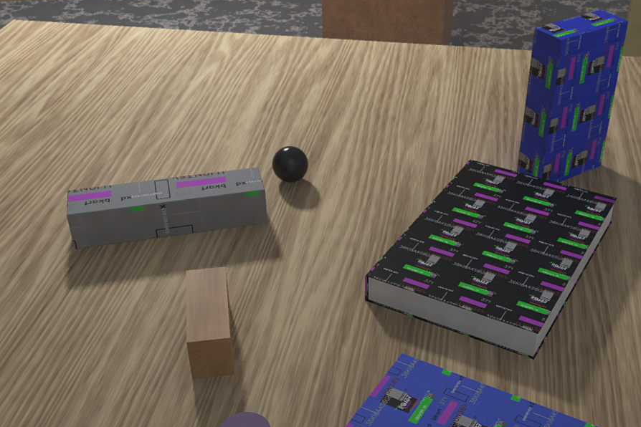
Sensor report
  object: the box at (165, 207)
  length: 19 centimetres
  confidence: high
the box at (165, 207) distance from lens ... 84 centimetres
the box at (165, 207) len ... 19 centimetres
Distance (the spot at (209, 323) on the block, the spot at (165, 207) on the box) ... 19 centimetres
